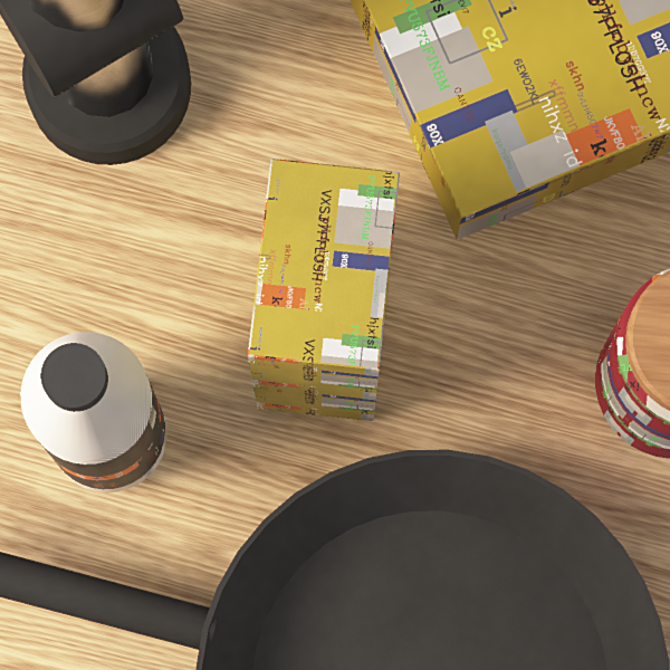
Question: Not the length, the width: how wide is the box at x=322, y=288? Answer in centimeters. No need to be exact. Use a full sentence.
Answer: Width-wise, the box at x=322, y=288 comes in at 6 centimeters.

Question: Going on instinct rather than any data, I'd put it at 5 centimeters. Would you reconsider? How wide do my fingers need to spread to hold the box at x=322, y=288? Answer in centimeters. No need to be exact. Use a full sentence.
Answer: Measured across, the box at x=322, y=288 comes to 6 centimeters.

